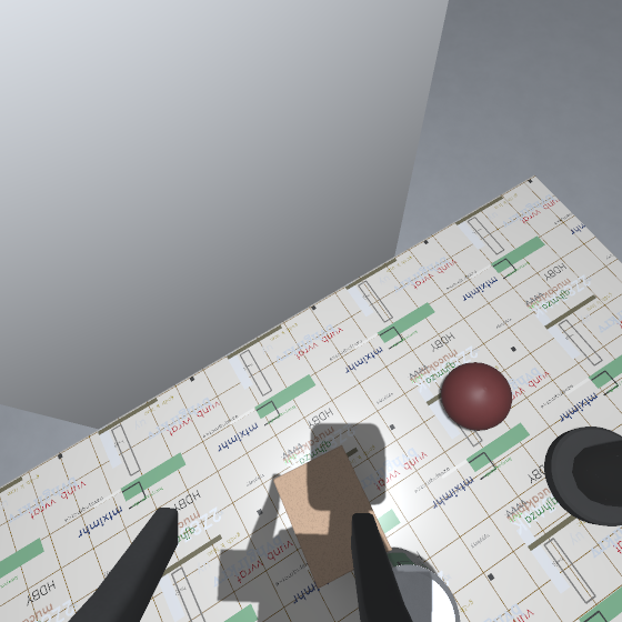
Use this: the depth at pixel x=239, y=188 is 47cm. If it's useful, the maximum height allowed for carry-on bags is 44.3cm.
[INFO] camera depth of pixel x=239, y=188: 47cm.
